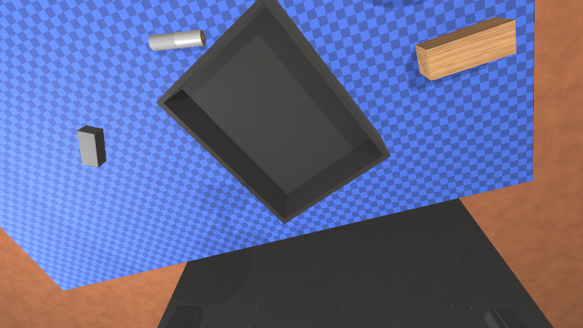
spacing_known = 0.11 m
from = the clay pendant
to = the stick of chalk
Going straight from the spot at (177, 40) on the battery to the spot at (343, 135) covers 0.24 m.
